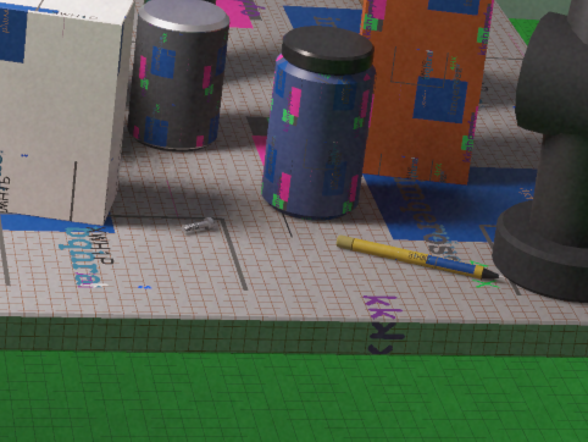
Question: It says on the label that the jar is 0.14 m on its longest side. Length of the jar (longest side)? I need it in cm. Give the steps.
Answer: Actual span ≈ 14.0 cm (given)
There's nothing to calculate: the length is 14.0 cm.
